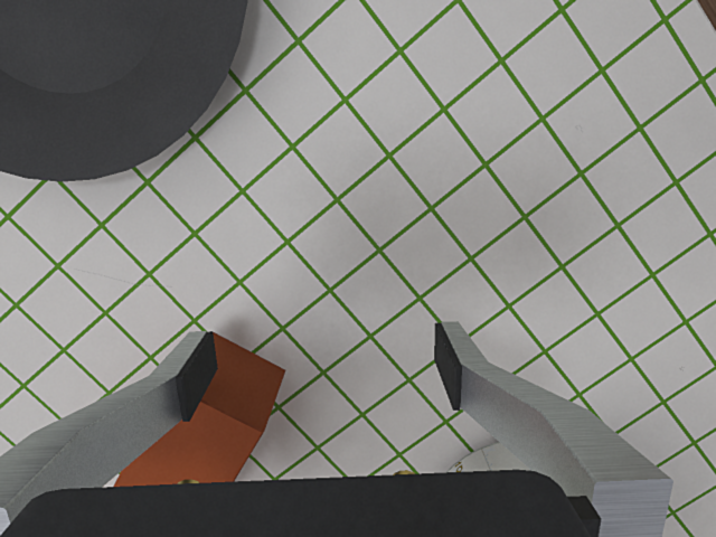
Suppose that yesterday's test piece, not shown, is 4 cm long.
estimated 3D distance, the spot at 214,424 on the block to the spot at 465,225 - 12 cm.
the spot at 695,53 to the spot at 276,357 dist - 20 cm.
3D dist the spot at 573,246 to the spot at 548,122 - 5 cm.
